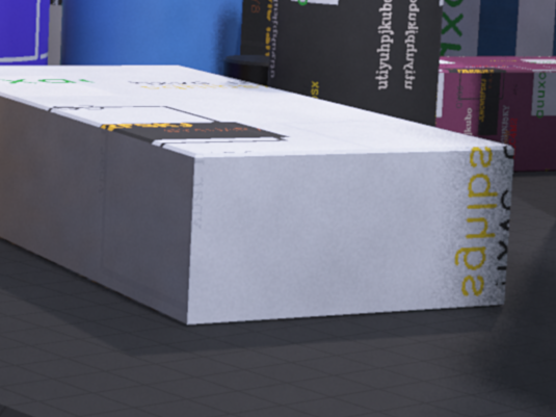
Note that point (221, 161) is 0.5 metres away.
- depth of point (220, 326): 0.507 metres.
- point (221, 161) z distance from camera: 0.5 metres.
